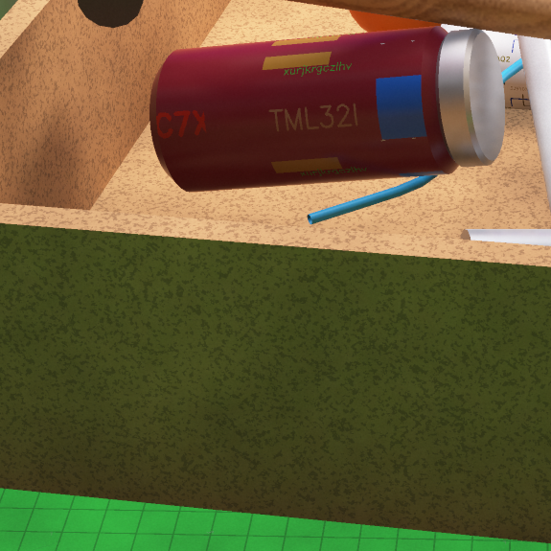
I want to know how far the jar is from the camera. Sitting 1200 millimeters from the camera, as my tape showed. According to the information above, 1200 millimeters.
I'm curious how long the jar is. 203 millimeters end to end.
